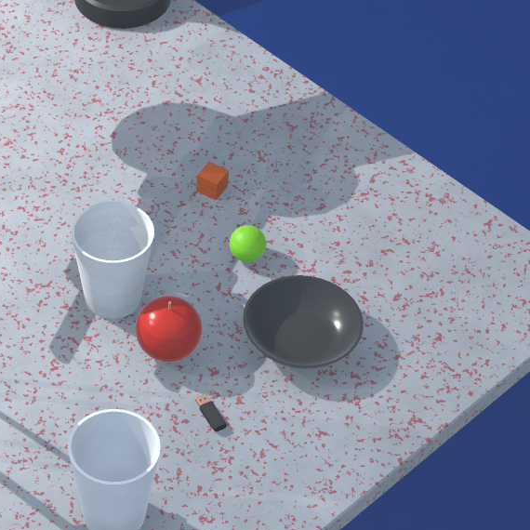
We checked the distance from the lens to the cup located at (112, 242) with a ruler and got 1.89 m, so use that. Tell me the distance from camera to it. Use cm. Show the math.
Depth: about 189.0 cm (given)
So the depth is 189.0 cm.
